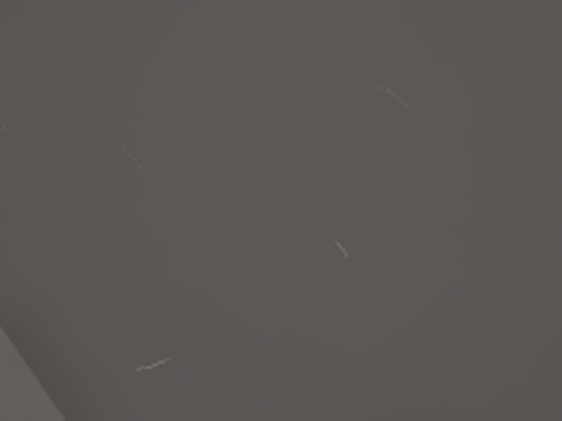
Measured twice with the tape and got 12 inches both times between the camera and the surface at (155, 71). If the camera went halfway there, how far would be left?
6 inches.

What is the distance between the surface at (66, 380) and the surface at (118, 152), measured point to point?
Roughly 5.2 inches.

